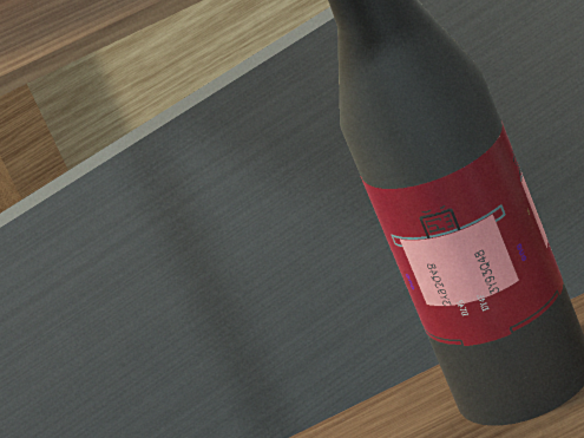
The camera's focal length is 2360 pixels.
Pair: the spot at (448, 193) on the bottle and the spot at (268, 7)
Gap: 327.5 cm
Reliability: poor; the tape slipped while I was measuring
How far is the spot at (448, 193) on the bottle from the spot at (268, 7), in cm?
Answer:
298.5 centimetres.
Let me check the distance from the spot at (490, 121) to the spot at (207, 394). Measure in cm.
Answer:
67.4 centimetres.
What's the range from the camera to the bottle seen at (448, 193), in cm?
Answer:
91.5 centimetres.
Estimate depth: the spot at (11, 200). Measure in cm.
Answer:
364 centimetres.
